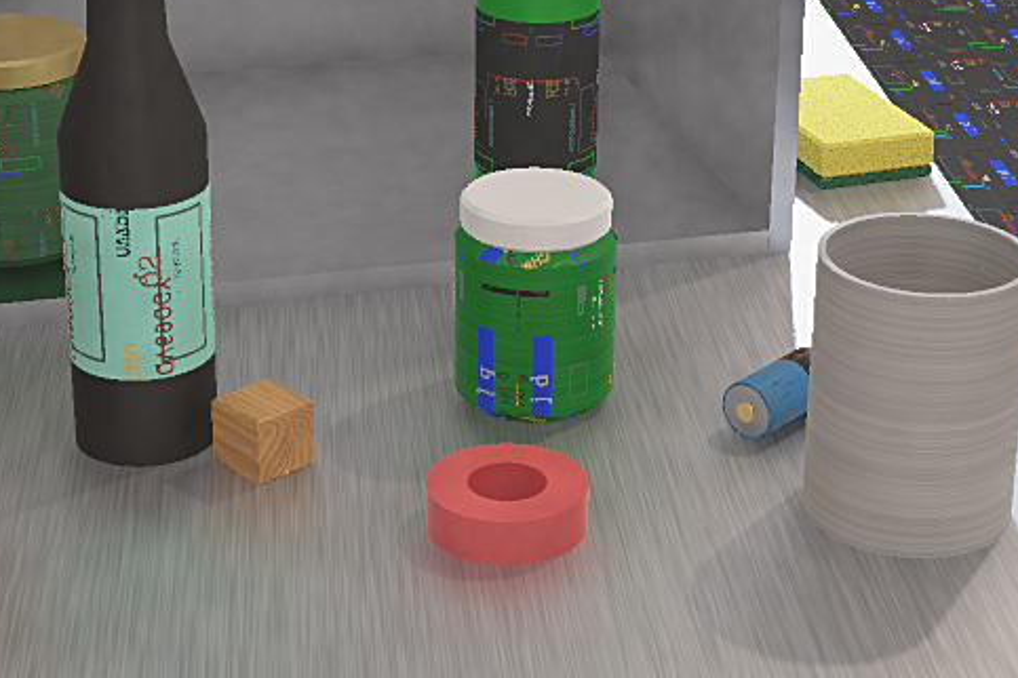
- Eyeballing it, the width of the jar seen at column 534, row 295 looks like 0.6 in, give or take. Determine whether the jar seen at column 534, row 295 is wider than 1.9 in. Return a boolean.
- true
